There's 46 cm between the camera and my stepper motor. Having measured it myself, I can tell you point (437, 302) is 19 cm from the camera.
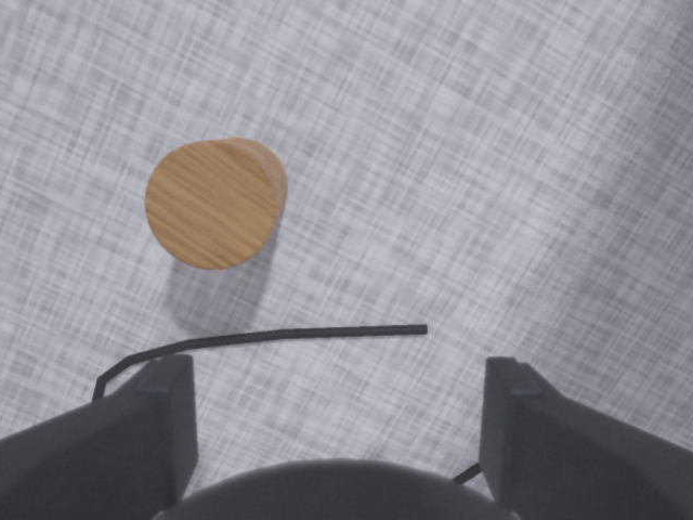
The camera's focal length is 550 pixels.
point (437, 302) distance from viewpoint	19 cm
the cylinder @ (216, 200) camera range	13 cm
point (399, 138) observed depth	18 cm
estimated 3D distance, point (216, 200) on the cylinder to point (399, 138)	7 cm
